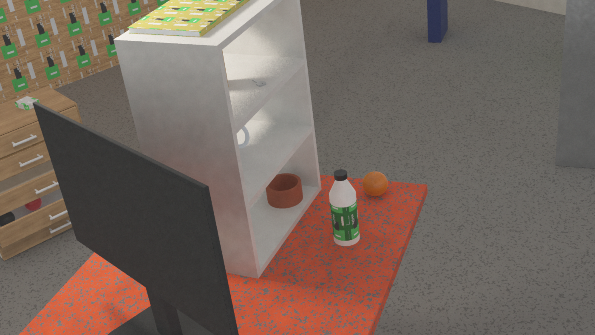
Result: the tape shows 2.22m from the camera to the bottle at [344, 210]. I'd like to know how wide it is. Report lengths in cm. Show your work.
Depth ≈ 222.0 cm (given)
Edges: (330, 209), (356, 206)
Apparent size = √((356 − 330)² + (209 − 206)²) = 26 px
Focal length ≈ 760 px
Real size = depth × apparent size ÷ focal length = 222.0 × 26 ÷ 760 = 7.6 cm
